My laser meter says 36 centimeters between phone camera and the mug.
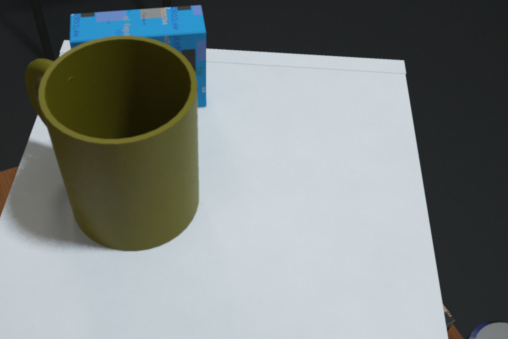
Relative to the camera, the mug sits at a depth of 36 centimeters.
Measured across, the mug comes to 7.6 centimeters.
